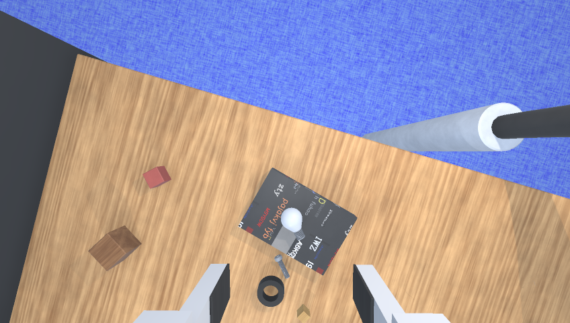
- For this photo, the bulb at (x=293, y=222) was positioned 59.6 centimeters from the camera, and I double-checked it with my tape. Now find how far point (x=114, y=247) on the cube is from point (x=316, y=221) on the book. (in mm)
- 507 mm
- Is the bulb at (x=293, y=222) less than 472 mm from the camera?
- No
